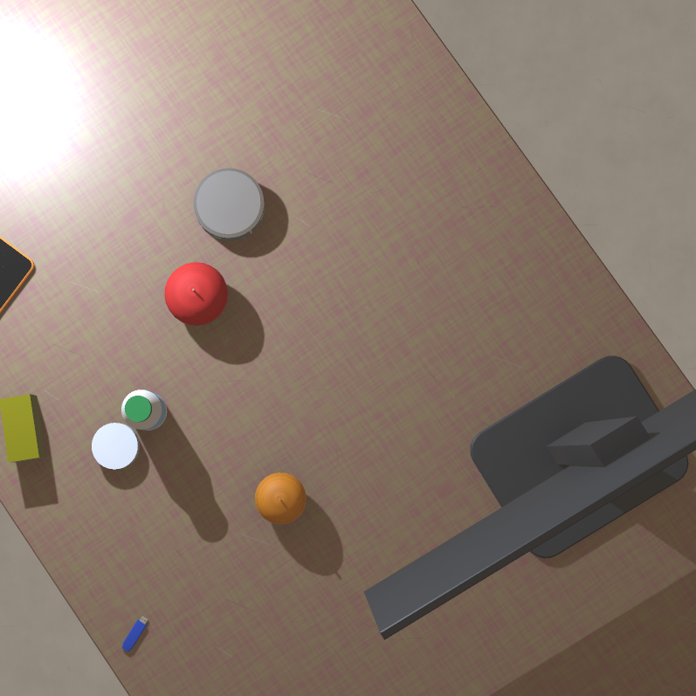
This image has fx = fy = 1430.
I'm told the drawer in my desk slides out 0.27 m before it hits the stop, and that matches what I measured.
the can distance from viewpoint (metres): 1.71
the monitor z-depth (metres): 1.47
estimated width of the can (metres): 0.08
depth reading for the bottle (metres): 1.62
